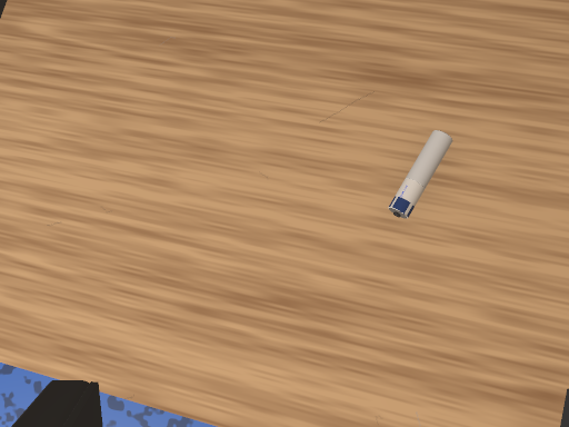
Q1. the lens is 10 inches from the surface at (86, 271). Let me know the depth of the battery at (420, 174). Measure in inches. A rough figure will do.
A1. 9 inches

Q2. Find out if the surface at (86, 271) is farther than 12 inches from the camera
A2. no

